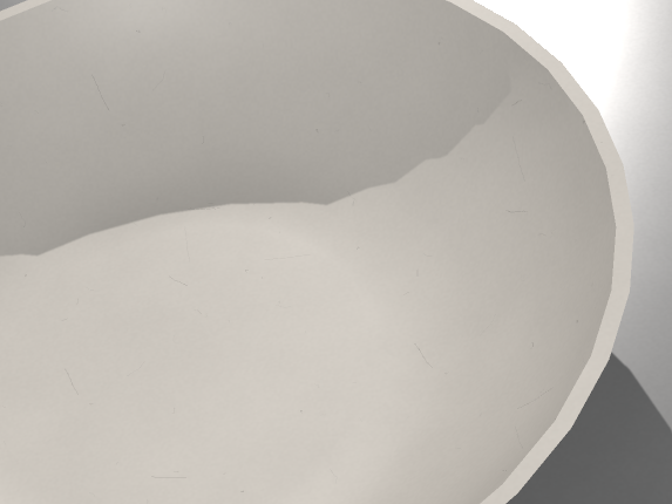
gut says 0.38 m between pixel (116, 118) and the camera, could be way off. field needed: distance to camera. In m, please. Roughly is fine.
about 0.42 m
